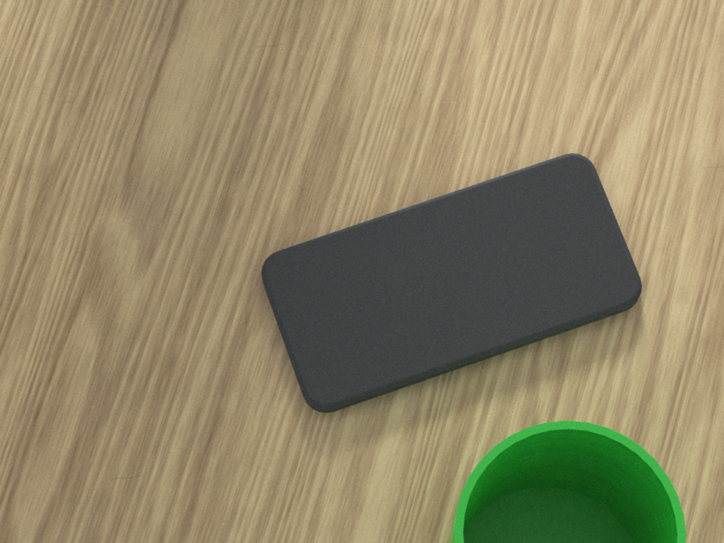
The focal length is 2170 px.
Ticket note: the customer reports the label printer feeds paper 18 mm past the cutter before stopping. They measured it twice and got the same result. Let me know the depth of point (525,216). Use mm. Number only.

878

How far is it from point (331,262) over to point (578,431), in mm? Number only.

157

